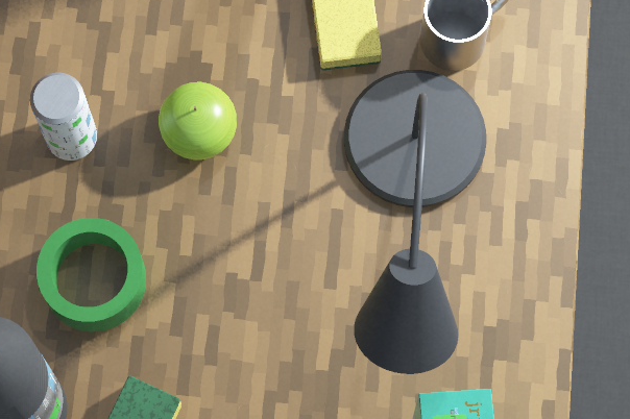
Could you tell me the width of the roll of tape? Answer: 0.3ft
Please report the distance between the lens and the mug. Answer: 7.2ft
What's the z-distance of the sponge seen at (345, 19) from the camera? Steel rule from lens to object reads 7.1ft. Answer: 7.1ft
